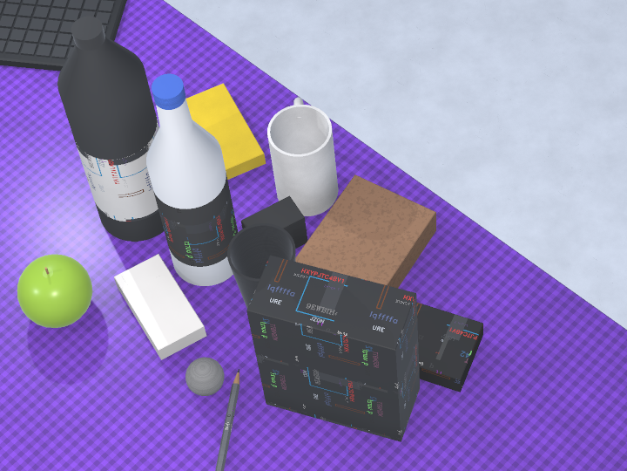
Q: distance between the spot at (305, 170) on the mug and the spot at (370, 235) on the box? 0.1 m.
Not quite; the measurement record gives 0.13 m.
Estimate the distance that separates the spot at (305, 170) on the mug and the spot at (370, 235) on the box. 0.13 m.
